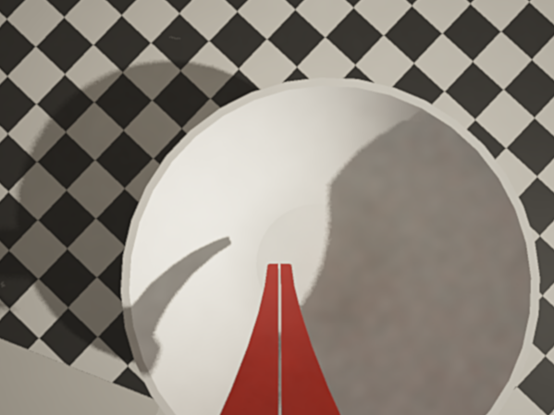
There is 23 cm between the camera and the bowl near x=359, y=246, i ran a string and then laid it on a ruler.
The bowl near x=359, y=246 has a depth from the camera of 23 cm.
